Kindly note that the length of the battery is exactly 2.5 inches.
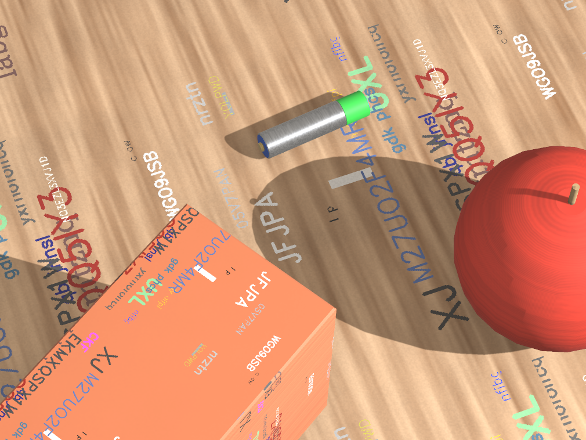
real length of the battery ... 2.5 inches
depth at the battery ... 40.8 inches
